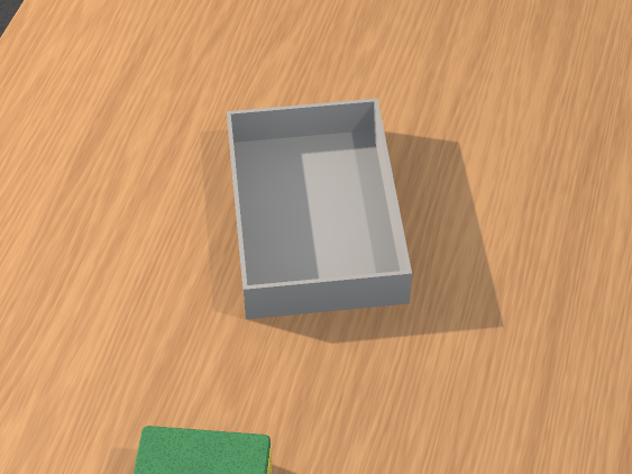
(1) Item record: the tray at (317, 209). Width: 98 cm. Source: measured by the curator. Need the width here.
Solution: About 98 millimetres, going by the photo. Is 98 cm a typo?
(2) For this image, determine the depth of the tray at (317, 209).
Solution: About 790 millimetres
